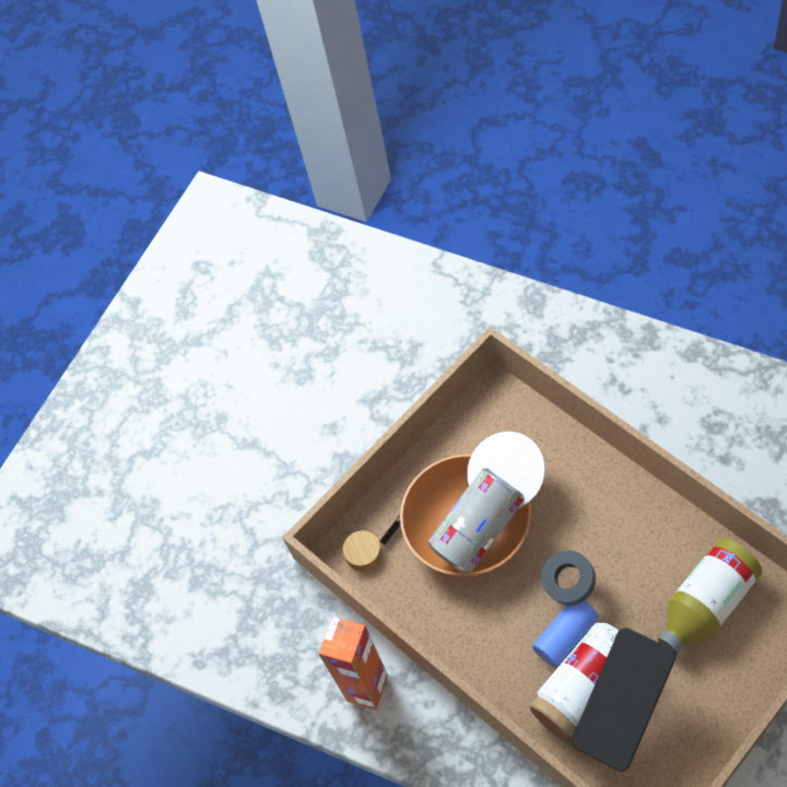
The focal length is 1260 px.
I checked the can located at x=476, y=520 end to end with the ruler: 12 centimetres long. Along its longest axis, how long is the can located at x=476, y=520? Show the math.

Physical size = 12.0 cm (as stated)
Answer: 12.0 cm
